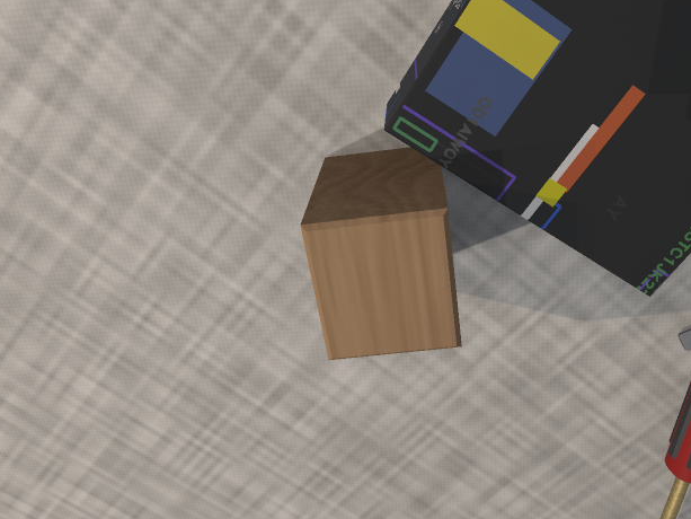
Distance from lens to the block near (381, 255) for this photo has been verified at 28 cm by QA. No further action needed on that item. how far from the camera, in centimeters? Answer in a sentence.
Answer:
The range from the camera to the block near (381, 255) is 28 cm.
